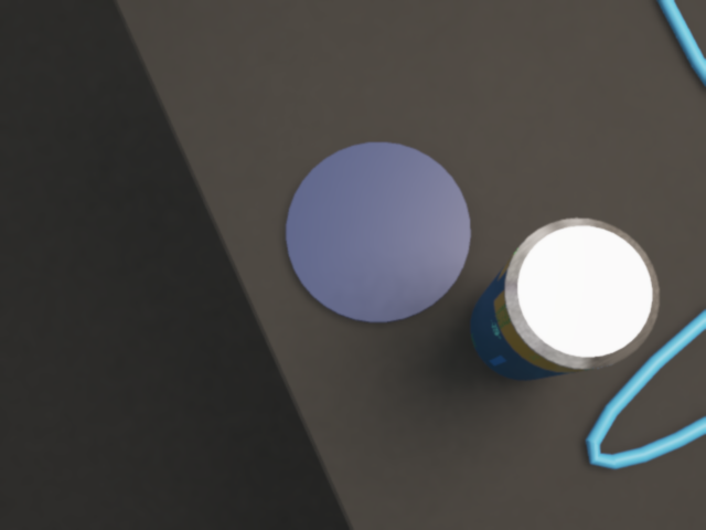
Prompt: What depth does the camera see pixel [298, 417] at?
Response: 1018 mm

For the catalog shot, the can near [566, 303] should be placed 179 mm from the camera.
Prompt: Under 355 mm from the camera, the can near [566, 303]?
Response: yep

